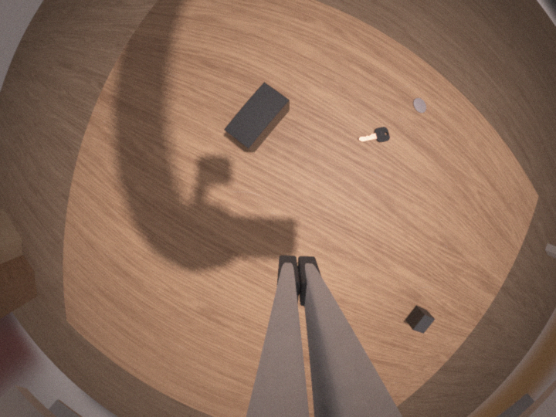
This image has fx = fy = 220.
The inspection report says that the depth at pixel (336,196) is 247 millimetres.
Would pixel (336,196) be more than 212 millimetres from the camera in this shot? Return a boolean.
true

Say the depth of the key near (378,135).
230 millimetres.

